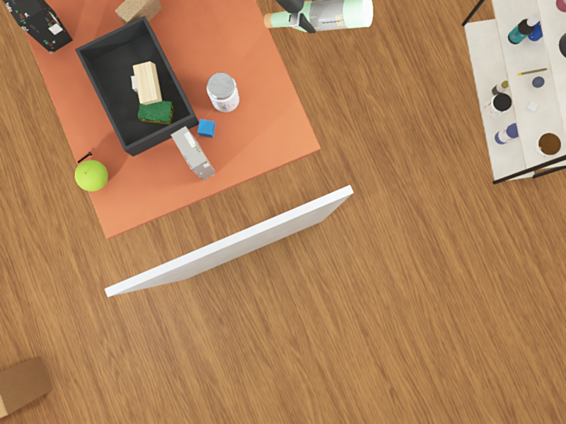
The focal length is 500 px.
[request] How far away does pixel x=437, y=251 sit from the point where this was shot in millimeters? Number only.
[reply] 2160
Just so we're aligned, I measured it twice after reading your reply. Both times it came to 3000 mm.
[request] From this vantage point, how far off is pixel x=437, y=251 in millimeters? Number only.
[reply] 3000
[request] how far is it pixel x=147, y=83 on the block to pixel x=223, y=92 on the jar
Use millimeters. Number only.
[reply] 282
